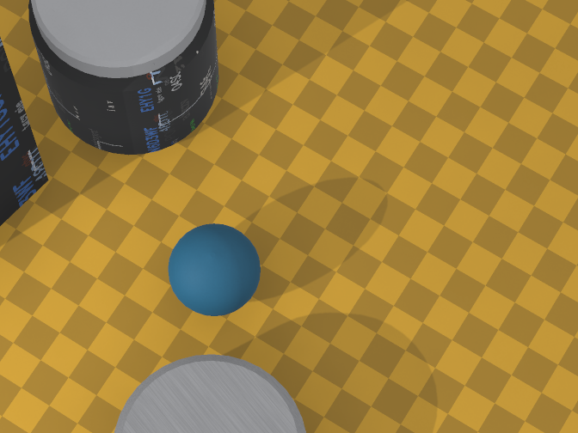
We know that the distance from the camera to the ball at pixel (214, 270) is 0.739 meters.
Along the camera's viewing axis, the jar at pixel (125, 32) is 0.714 meters out.
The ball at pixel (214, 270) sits 0.739 meters from the camera.
